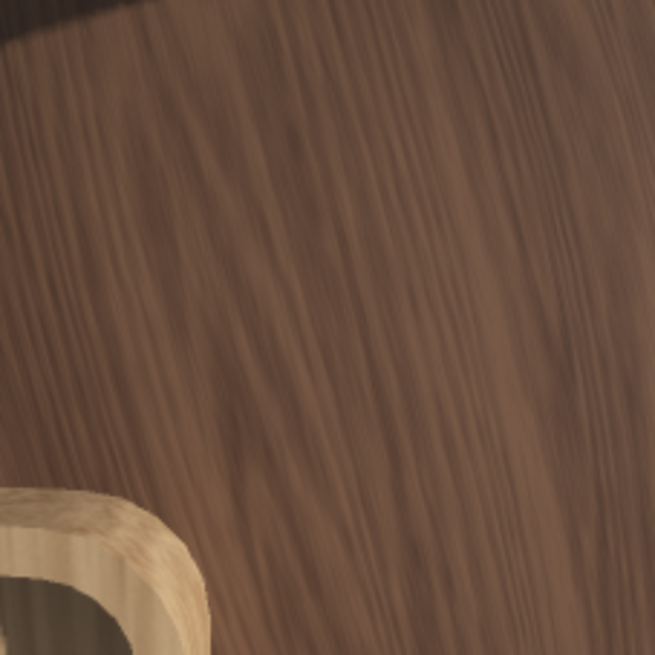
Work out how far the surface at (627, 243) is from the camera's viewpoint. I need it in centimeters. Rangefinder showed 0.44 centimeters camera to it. Roughly 12.8 centimeters. The 0.44 centimeters figure must have the wrong number or unit.
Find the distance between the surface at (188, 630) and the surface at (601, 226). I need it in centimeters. 9.2 centimeters
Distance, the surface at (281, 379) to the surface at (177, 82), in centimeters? 5.2 centimeters
